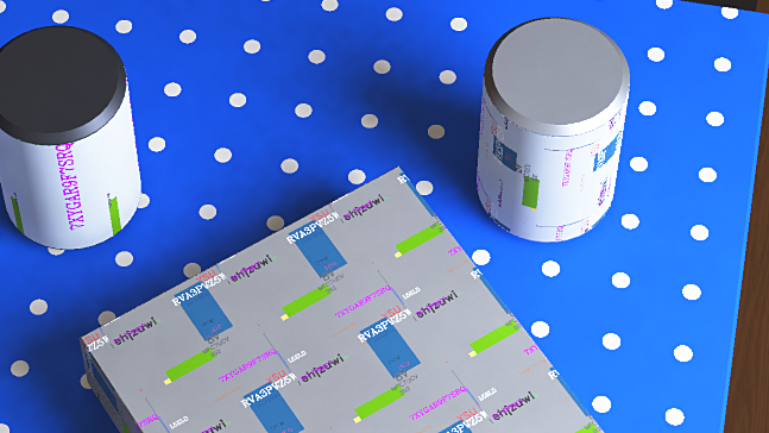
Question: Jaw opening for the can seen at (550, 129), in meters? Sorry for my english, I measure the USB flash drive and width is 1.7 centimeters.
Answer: approx. 0.07 m

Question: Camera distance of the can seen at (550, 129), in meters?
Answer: approx. 1.26 m

